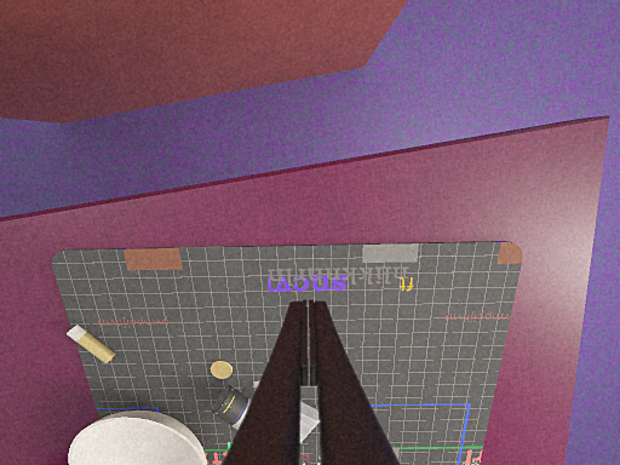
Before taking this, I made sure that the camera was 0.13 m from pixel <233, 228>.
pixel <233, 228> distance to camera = 0.13 m
